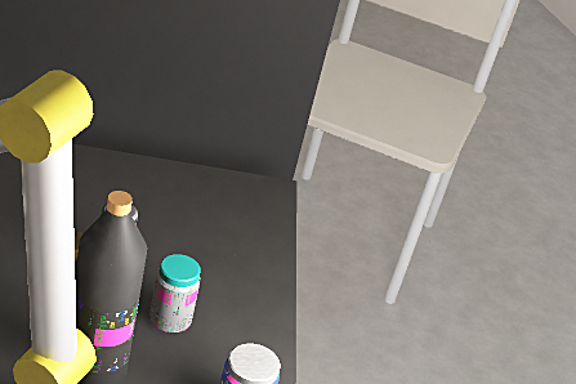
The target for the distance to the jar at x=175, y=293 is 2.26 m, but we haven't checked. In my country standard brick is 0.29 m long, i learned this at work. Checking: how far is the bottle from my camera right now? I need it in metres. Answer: 1.52 m
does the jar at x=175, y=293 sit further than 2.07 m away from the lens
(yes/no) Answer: no
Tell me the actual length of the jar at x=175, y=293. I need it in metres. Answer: 0.12 m
